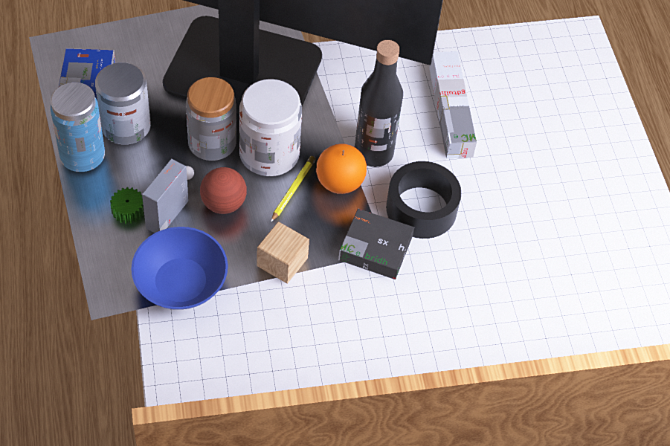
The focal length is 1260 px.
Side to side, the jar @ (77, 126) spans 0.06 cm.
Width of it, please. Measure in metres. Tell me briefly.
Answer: Roughly 0.06 metres. The 0.06 cm figure must have the wrong number or unit.
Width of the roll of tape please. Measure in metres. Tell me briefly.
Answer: 0.1 metres wide.
